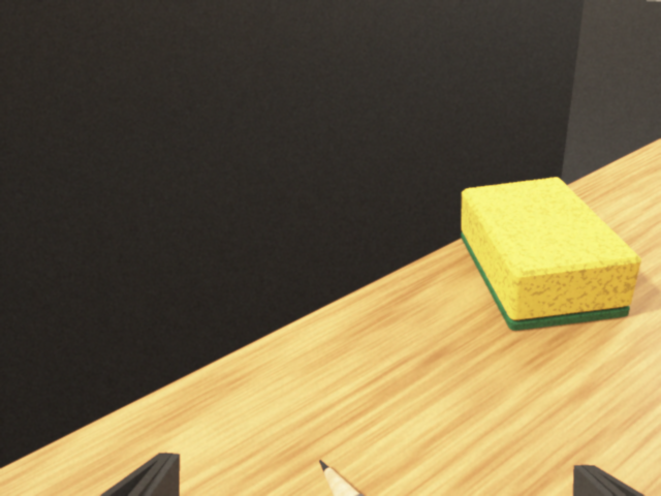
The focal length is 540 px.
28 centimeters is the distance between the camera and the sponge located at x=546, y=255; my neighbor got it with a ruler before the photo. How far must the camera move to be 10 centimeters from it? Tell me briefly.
That would be 18 centimeters.
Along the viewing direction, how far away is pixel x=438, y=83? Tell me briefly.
It's 82.8 centimeters away.
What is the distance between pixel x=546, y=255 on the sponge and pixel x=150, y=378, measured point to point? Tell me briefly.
Straight line: 61.7 centimeters.
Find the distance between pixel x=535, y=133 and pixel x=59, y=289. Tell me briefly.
84.1 centimeters
